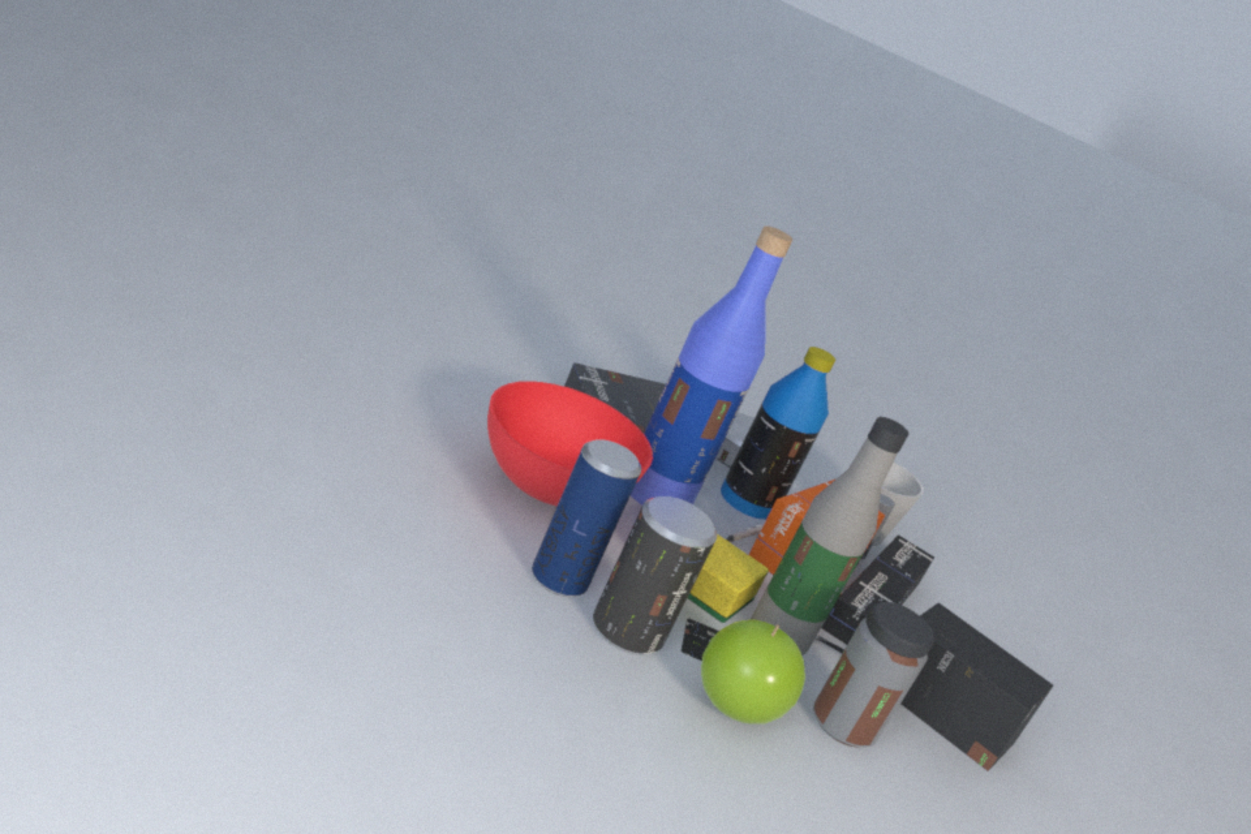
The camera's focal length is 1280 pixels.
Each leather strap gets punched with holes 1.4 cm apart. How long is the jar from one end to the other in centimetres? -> 12.3 cm
